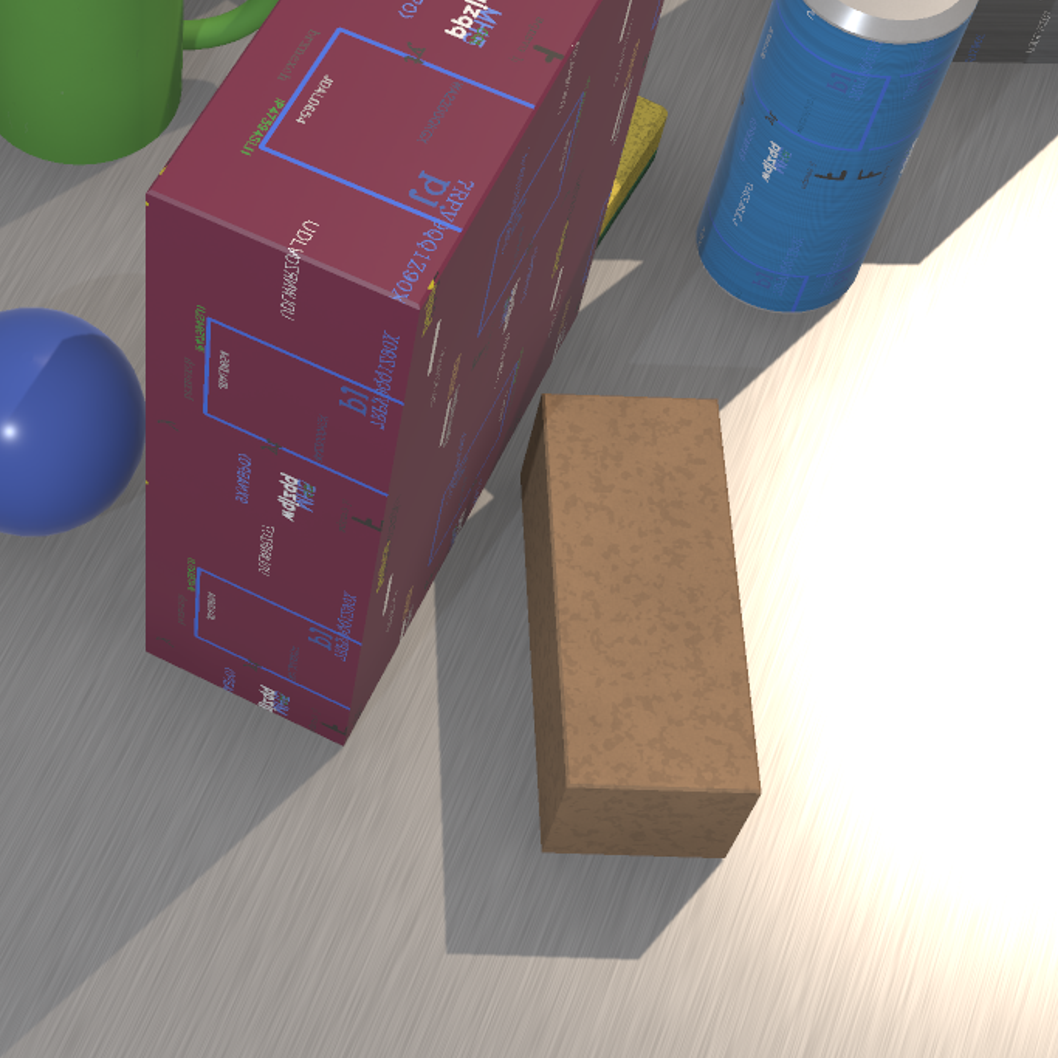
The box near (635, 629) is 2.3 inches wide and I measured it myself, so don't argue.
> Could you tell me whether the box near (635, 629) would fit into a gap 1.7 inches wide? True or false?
false
